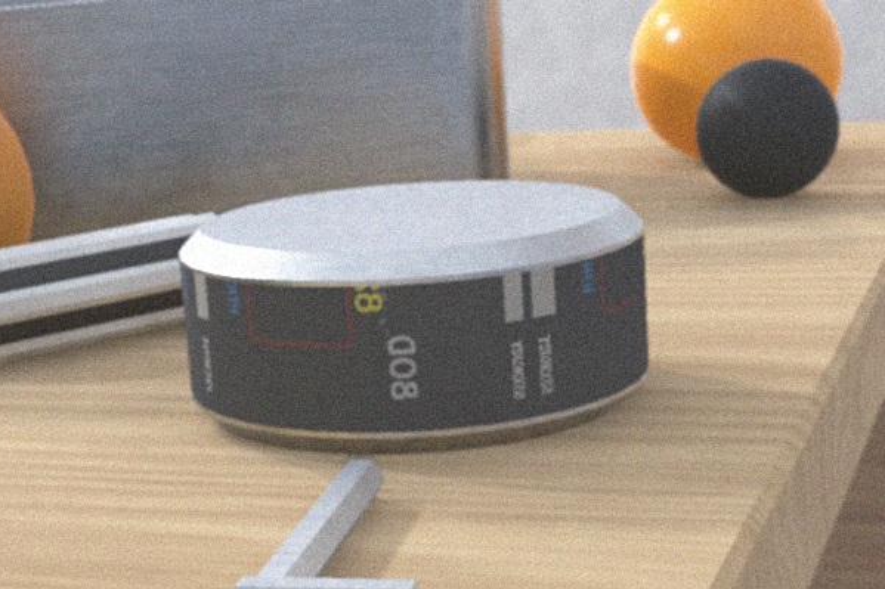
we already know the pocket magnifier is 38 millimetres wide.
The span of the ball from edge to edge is 38 millimetres.
